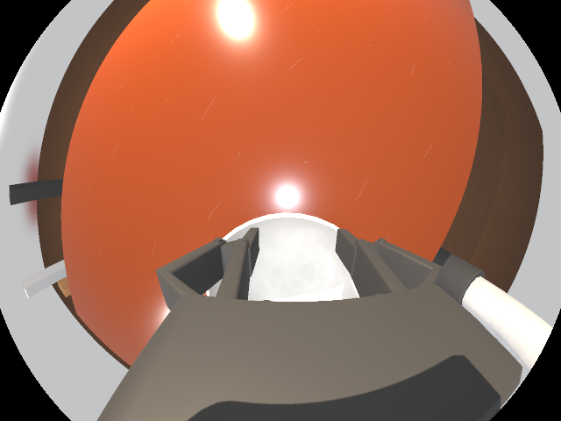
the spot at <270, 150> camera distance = 18.4 cm
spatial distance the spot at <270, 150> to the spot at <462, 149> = 28.3 cm
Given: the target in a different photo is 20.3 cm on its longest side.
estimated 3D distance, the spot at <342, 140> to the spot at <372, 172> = 4.9 cm
